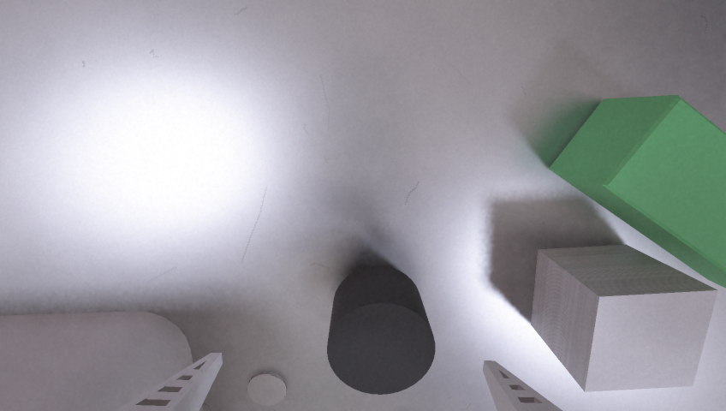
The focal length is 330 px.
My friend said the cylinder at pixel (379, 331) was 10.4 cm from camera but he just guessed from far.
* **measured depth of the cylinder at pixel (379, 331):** 13 cm
